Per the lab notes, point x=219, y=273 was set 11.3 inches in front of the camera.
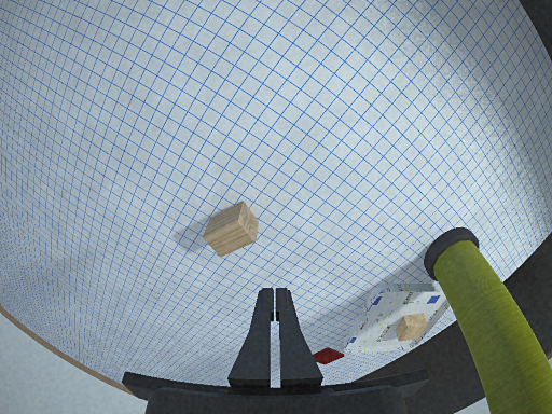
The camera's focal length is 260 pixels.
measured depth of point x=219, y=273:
11.3 inches.
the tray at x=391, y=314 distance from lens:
12.7 inches.
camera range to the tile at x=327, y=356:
14.9 inches.
